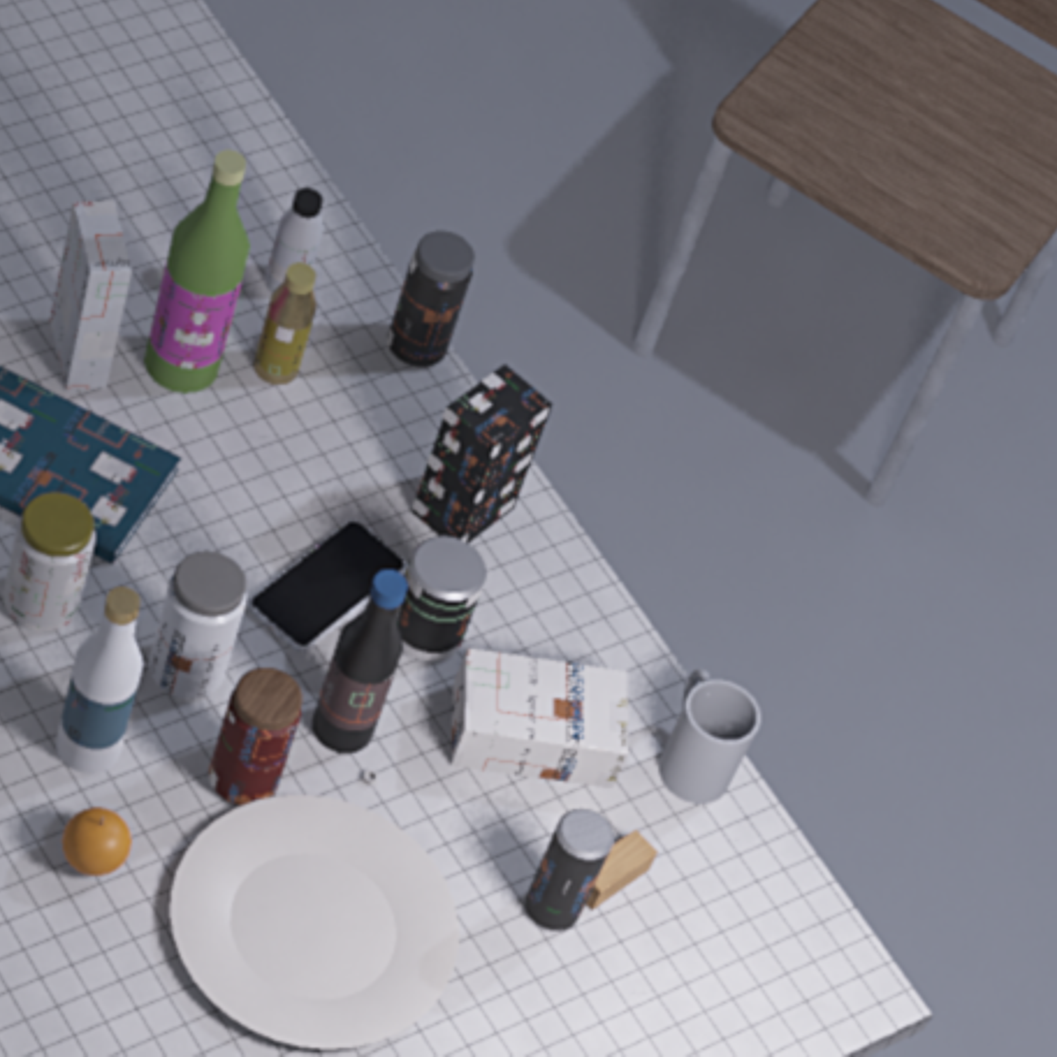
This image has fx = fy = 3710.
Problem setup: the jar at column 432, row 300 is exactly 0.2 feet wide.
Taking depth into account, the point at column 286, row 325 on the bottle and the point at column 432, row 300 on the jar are 0.5 feet apart.
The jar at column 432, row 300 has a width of 0.2 feet.
